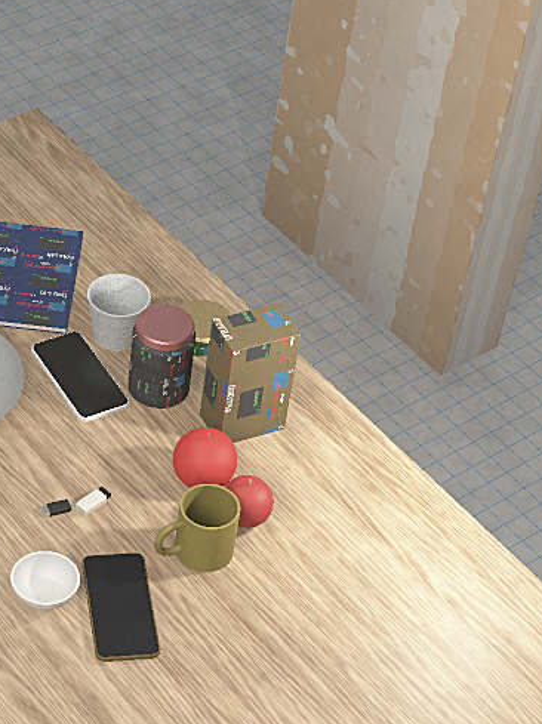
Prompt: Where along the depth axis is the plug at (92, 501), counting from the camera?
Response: 2.6 m

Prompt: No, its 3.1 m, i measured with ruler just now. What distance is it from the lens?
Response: 3.1 m

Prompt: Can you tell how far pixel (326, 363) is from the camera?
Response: 4.59 m

